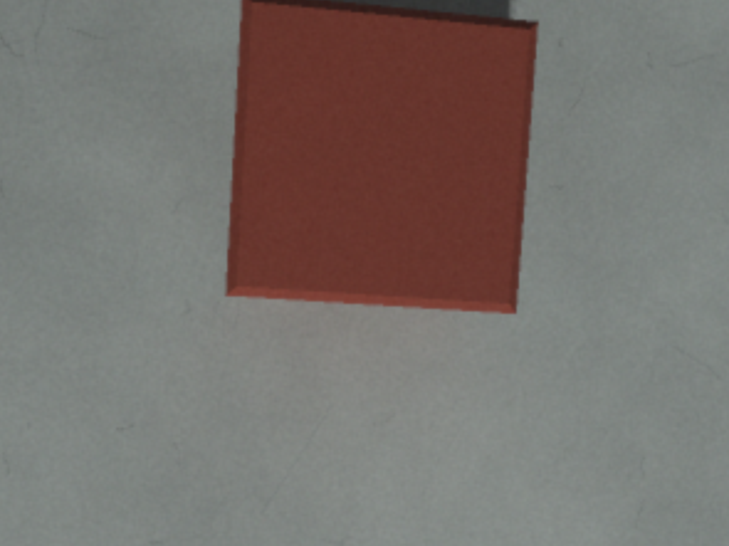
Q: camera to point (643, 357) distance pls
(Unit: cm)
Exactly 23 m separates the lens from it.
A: About 23 centimeters, going by the photo. Is 23 m a typo?
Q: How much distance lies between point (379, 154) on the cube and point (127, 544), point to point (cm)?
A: Roughly 8 centimeters.
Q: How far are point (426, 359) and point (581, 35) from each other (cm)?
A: Roughly 6 centimeters.
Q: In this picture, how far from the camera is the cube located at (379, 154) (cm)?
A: Roughly 18 centimeters.
